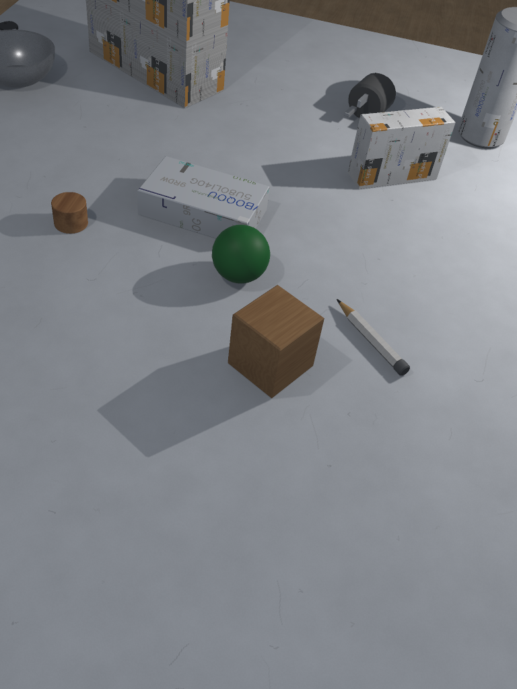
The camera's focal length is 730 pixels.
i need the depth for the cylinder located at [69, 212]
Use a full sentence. The distance from the camera to the cylinder located at [69, 212] is 62.1 cm.
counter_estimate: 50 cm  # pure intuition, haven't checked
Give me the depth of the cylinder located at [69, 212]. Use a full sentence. The depth at the cylinder located at [69, 212] is 62.1 cm.
